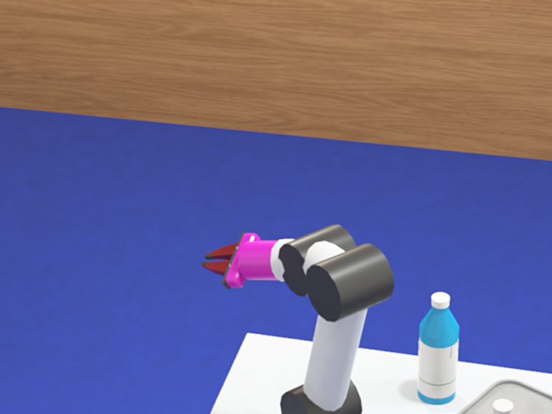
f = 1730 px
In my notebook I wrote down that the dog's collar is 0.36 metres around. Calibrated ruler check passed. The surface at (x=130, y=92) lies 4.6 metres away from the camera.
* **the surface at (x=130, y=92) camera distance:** 4.6 metres
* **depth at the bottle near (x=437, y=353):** 2.46 metres
